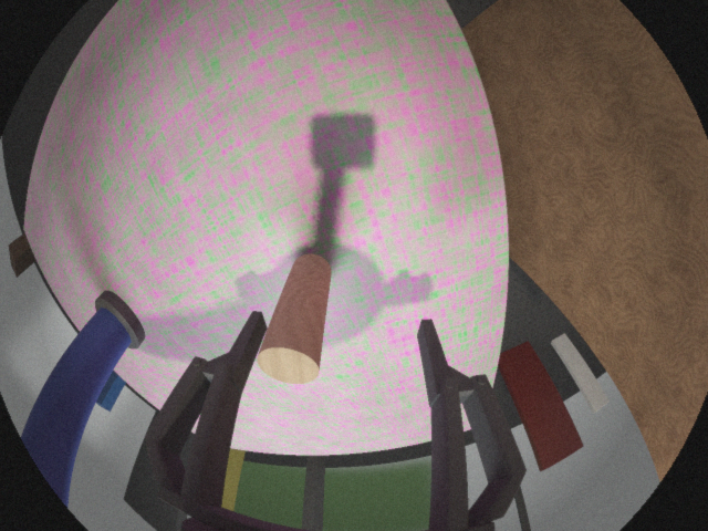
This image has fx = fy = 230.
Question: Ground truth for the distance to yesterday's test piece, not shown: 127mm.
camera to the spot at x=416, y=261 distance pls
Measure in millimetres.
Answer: About 161mm.

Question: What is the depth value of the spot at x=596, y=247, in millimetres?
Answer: About 308mm.

